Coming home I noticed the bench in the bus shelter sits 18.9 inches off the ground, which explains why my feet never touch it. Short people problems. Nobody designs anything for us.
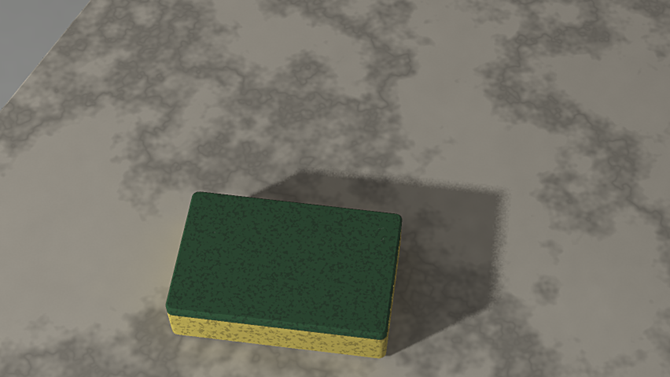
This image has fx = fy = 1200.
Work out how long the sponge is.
3.9 inches, roughly.
